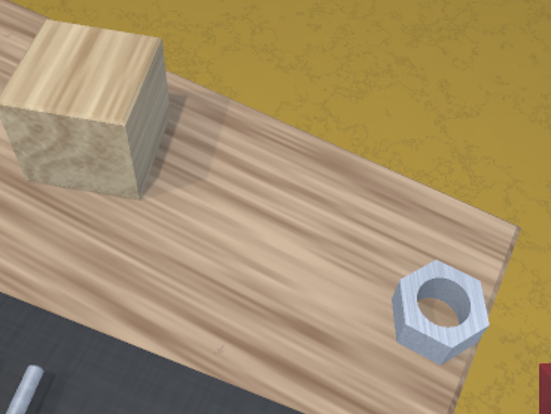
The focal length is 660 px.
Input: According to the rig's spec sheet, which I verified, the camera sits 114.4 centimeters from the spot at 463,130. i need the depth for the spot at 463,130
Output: 114.4 centimeters
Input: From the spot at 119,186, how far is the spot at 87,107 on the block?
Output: 3.2 centimeters
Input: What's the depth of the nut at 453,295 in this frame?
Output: 19.2 centimeters
